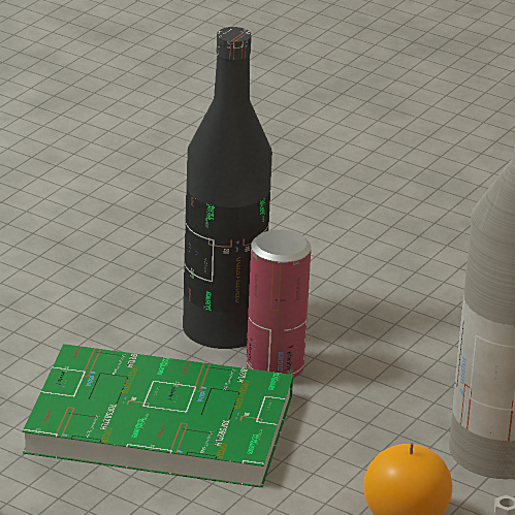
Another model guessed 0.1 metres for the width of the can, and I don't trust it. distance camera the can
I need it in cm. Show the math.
Physical span ≈ 5.1 cm
Opposite edges: (249, 301), (306, 305)
Apparent span = √((306 - 249)² + (305 - 301)²) = 57 px
Focal length ≈ 2580 px
Distance = focal length × physical span / apparent span = 2580 × 5.1 / 57 = 230.8 cm
